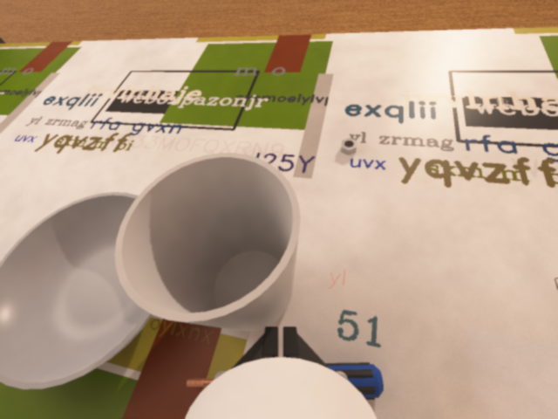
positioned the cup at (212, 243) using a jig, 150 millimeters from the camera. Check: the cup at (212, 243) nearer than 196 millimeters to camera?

yes

